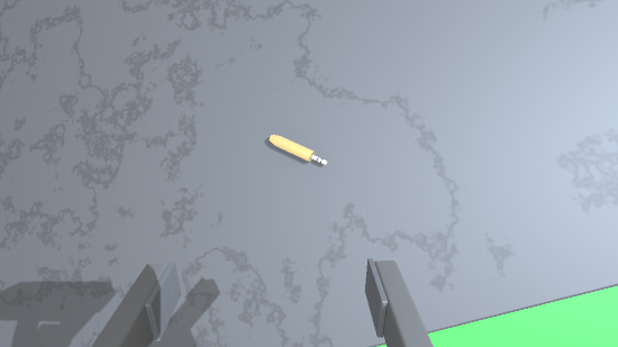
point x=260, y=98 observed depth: 297 mm
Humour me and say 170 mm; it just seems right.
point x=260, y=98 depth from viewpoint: 297 mm
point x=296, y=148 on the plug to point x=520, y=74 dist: 181 mm
